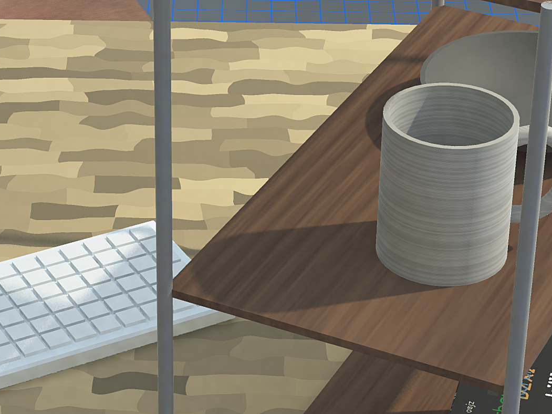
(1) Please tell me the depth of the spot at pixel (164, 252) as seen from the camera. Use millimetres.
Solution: 1094 mm or so.
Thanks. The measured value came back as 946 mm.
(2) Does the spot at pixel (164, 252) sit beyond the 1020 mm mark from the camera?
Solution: no
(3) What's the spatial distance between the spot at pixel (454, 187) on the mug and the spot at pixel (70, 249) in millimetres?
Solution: Straight line: 431 mm.
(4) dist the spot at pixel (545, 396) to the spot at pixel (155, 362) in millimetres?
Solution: Straight line: 257 mm.
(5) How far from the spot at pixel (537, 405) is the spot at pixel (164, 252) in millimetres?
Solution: I get 251 mm.
